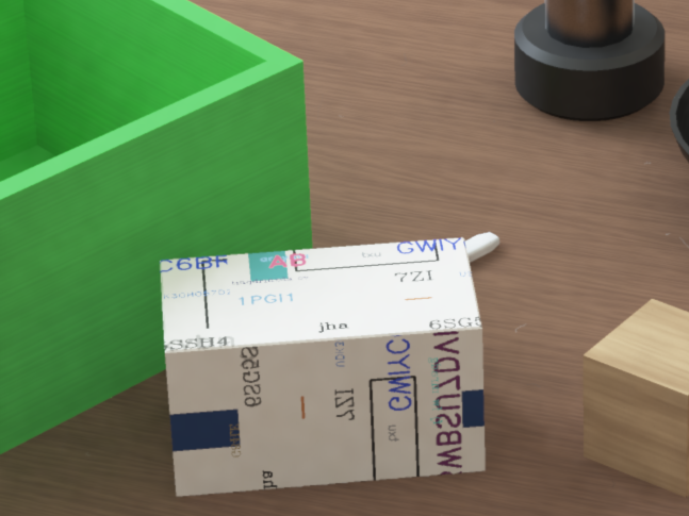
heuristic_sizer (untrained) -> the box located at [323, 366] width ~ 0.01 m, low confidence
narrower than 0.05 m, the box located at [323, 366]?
nope
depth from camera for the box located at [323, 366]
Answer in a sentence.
Along the camera's viewing axis, the box located at [323, 366] is 1.39 m out.
